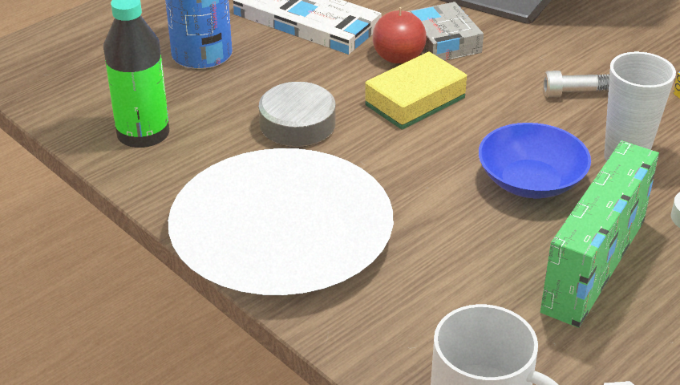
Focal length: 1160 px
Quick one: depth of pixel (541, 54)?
approx. 1.416 m
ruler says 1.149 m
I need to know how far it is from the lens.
1.149 m
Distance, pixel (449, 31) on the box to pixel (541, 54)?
approx. 0.096 m
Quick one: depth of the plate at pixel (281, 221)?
approx. 0.947 m
